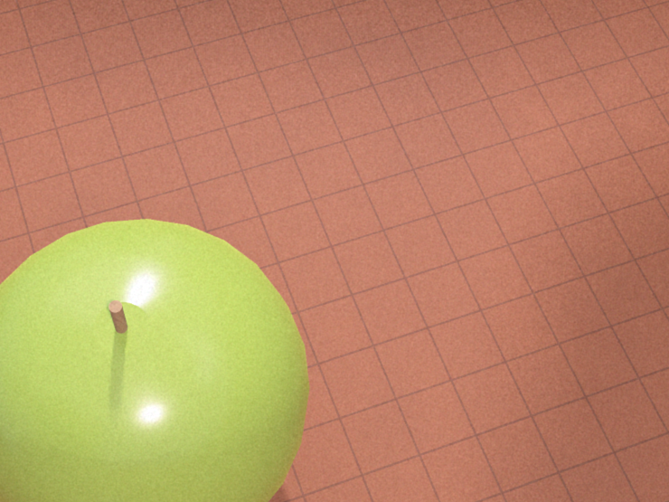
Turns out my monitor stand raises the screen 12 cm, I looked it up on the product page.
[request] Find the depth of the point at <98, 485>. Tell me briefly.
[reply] 20.2 cm, roughly.
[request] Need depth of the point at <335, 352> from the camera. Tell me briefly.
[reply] About 28.2 cm from the camera.
